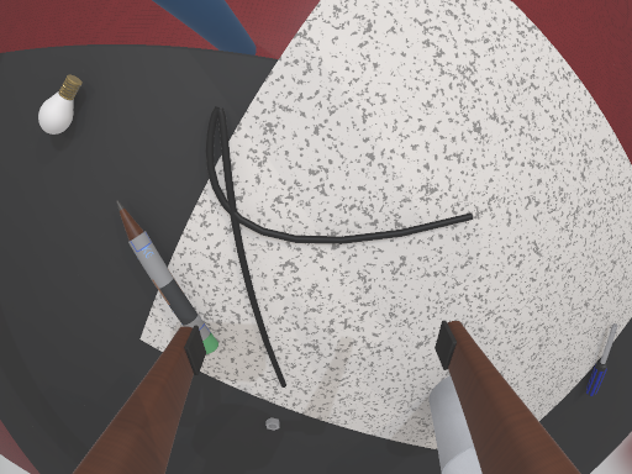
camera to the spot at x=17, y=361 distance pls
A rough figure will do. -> 27 cm
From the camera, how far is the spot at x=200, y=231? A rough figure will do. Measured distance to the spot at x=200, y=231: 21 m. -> 21 m can't be right. It looks like about 21 cm.
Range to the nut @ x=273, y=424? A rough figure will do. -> 28 cm
